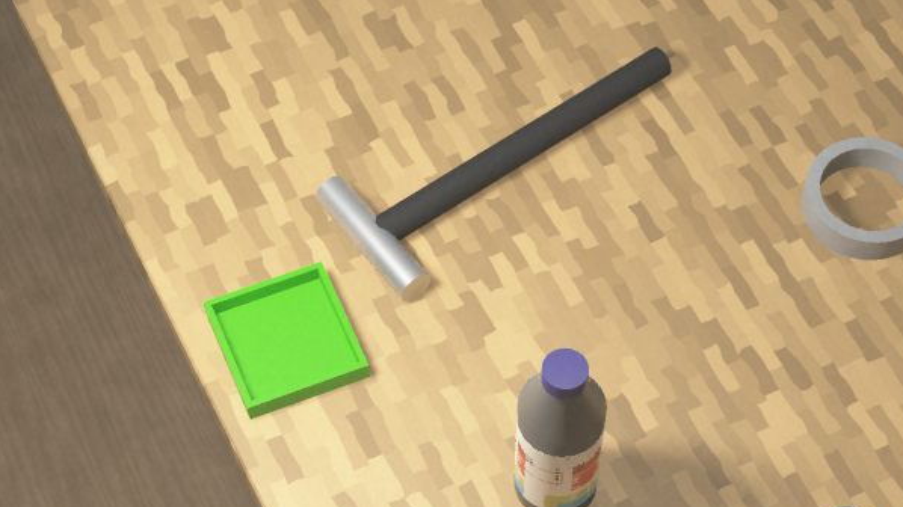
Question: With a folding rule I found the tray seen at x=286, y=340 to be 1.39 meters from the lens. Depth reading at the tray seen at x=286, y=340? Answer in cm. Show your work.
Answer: Distance from the camera ≈ 139.0 cm (as stated)
No estimate is needed, so the answer is 139.0 cm.
